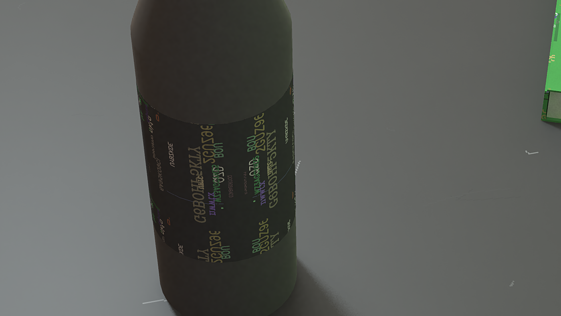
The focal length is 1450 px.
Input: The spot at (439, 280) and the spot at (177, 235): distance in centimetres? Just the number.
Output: 12.2
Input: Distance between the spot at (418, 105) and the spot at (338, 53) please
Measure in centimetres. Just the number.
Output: 5.5
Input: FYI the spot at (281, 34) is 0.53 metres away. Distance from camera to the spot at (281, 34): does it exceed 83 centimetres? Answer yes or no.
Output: No.
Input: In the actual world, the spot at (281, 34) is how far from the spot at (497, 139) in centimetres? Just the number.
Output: 19.8
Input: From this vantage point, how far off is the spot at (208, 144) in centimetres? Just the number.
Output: 54.2
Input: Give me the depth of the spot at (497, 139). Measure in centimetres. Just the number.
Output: 69.5
